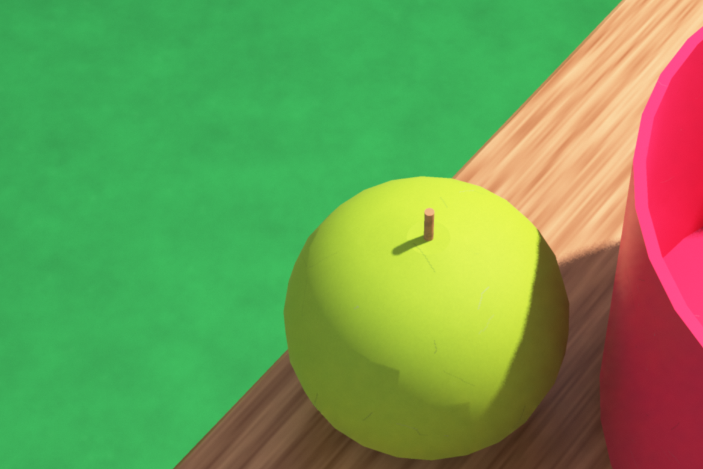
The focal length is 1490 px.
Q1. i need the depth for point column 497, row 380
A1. Depth: 370 millimeters.

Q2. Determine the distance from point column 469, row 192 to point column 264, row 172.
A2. Roughly 1029 millimeters in a straight line.

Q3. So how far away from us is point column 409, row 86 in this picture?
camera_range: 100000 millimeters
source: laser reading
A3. It looks closer to 1475 millimeters, so I'd double-check that 100000 millimeters.

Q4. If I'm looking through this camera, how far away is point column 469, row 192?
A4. About 389 millimeters.

